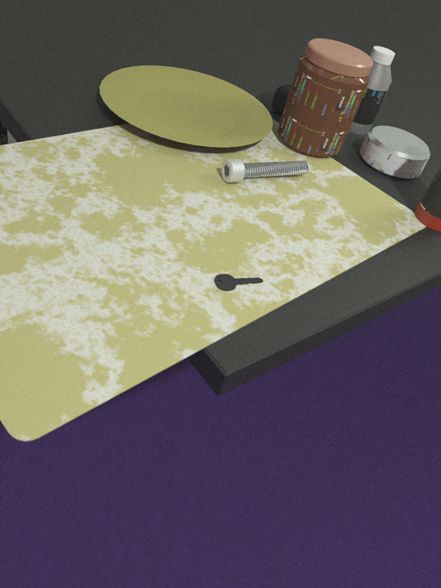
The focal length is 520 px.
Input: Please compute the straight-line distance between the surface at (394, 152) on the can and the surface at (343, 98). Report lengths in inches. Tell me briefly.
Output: Estimated: 4 inches.
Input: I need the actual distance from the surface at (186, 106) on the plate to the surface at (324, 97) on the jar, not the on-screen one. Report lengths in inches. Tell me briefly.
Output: I get 7.1 inches.
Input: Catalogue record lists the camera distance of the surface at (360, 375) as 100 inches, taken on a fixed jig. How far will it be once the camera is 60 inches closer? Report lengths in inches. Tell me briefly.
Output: Going by the figure you gave, it's 40 inches.
